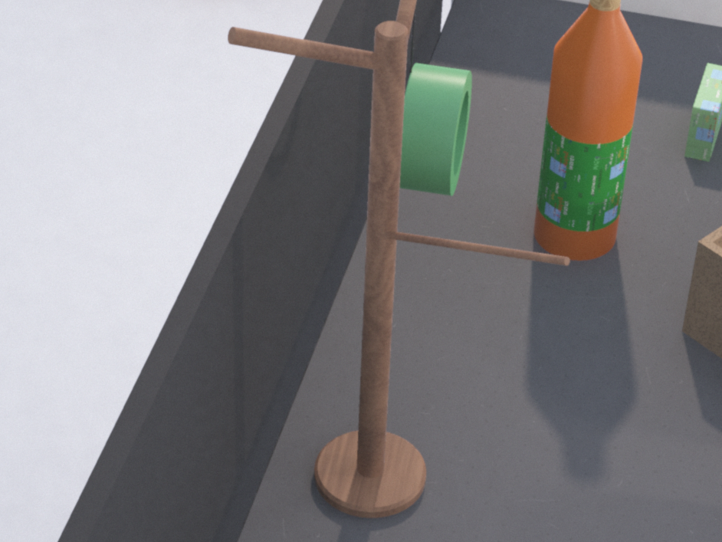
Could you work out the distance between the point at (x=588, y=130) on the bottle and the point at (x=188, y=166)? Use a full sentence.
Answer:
From the point at (x=588, y=130) on the bottle to the point at (x=188, y=166) it is 1.76 meters.
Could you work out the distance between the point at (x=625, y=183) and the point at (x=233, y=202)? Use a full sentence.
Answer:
The straight-line distance between the point at (x=625, y=183) and the point at (x=233, y=202) is 0.65 meters.
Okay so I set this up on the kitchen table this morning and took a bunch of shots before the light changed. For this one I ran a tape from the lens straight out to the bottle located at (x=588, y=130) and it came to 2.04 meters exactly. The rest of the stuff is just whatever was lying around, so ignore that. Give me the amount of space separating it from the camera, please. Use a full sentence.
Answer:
Measured from the camera, the bottle located at (x=588, y=130) is 2.04 meters away.
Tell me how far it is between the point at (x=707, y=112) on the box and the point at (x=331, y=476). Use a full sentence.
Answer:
Measured in 3D, the distance from the point at (x=707, y=112) on the box to the point at (x=331, y=476) is 0.65 meters.
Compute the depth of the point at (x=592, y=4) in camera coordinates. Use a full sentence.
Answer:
The camera is separated from the point at (x=592, y=4) by 1.98 meters.
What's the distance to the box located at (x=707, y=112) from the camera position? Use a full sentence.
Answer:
In camera coordinates, the box located at (x=707, y=112) has a depth of 2.24 meters.
